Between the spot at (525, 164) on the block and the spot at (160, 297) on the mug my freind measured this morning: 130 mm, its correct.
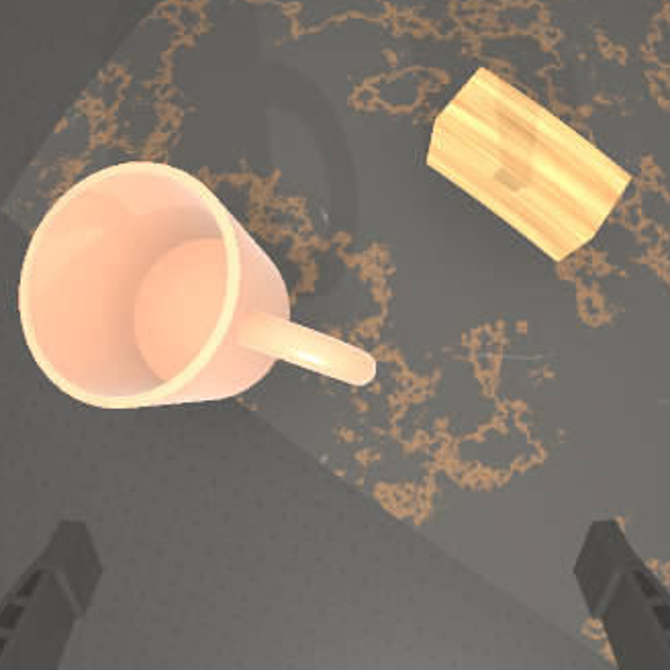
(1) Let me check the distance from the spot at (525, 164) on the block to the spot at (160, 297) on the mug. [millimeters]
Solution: 130 mm.
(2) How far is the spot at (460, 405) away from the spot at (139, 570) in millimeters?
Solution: 134 mm.
